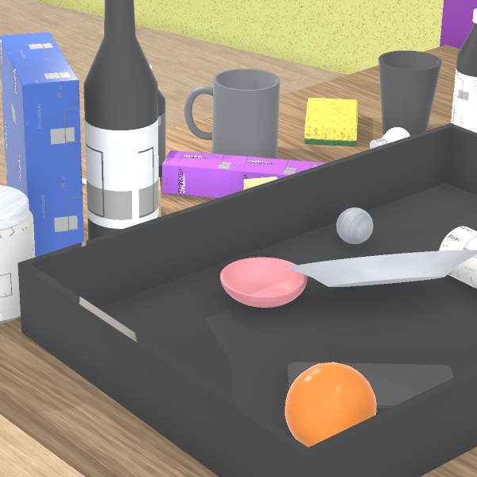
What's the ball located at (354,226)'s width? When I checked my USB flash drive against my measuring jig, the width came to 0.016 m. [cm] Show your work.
Distance from the camera ≈ 148.2 cm
Opposite edges: (336, 225), (372, 225)
Apparent span = 372 − 336 = 36 px
Focal length ≈ 1380 px
Actual span = distance from the camera × apparent span / focal length = 148.2 × 36 / 1380 = 3.9 cm
